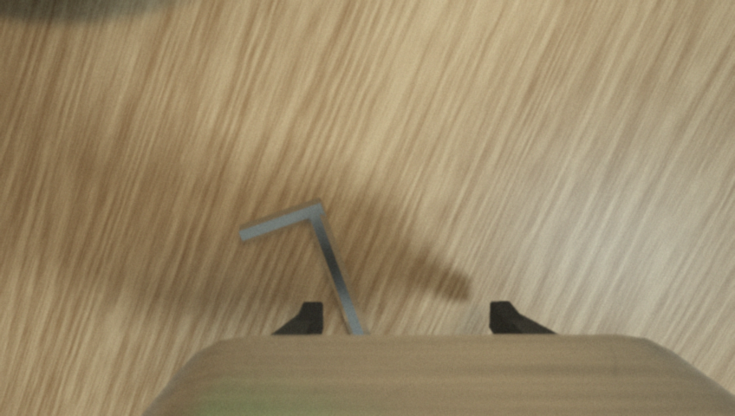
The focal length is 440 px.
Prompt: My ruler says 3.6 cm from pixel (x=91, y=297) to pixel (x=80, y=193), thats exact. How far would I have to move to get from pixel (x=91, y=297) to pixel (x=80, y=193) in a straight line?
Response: 3.6 cm

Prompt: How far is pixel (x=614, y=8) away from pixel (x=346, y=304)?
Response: 12.6 cm

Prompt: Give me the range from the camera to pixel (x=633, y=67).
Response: 13.8 cm

